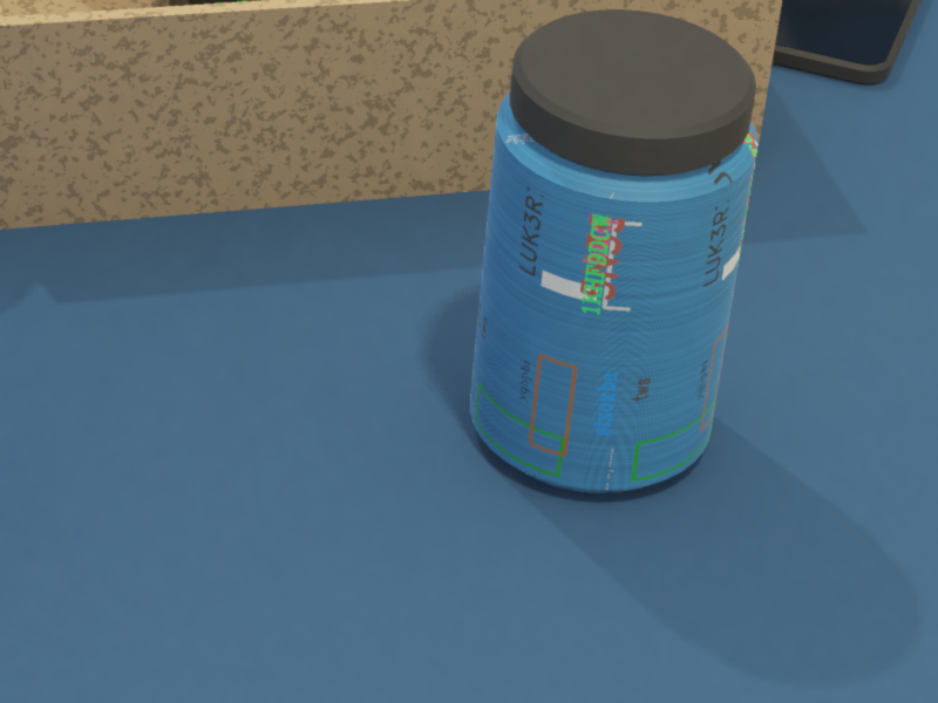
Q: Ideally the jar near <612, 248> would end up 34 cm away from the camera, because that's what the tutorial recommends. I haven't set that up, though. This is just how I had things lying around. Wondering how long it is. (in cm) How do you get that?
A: Distance ≈ 77.2 cm
Endpoints: (569, 488), (646, 12)
Size in pixels = √((646 - 569)² + (488 - 12)²) = 482 px
Focal length ≈ 2720 px
Actual size = distance · size in pixels / focal length = 77.2 · 482 / 2720 = 13.7 cm
